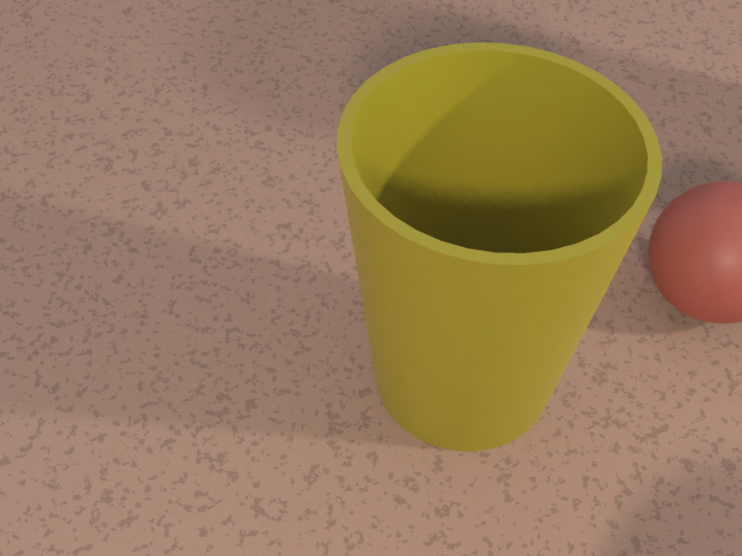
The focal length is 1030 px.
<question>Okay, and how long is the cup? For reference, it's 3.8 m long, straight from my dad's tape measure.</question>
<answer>Roughly 3.8 inches. The 3.8 m figure must have the wrong number or unit.</answer>
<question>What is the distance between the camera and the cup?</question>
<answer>I'd estimate 10.6 inches.</answer>
